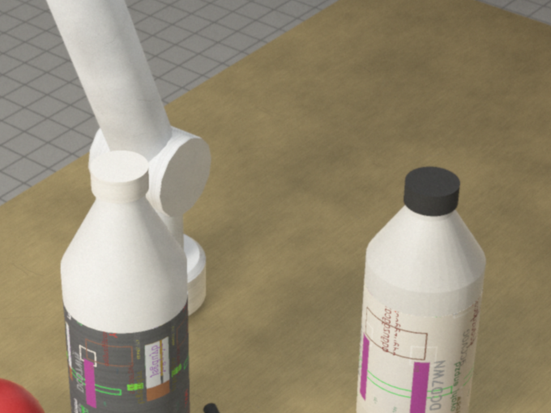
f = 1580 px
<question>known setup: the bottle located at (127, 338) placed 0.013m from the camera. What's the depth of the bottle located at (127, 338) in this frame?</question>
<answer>It looks closer to 0.831m, so I'd double-check that 0.013m.</answer>
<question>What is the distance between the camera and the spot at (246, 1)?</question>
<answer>2.821m.</answer>
